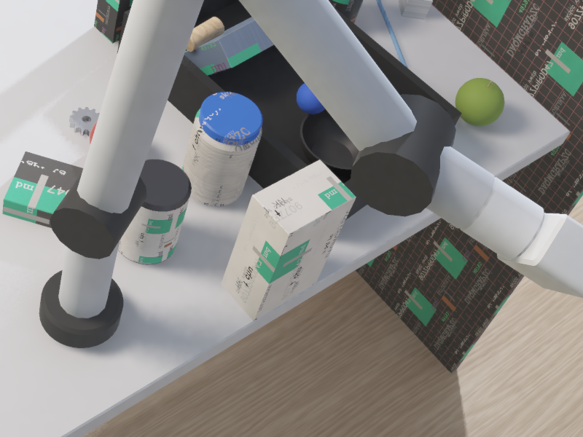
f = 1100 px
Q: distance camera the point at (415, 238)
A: roughly 2316 mm
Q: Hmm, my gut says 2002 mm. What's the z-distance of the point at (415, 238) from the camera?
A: roughly 2316 mm
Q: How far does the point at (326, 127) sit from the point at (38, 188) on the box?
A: roughly 396 mm
